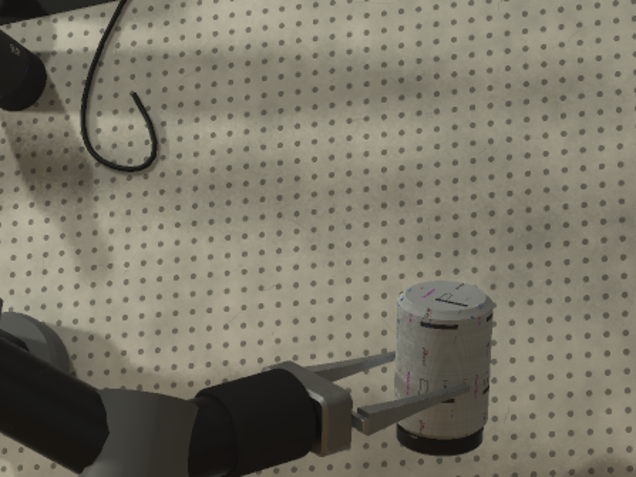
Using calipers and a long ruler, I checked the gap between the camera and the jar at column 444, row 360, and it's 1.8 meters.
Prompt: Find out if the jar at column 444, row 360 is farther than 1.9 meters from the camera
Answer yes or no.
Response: No.

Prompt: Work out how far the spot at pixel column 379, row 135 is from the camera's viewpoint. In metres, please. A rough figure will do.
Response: 2

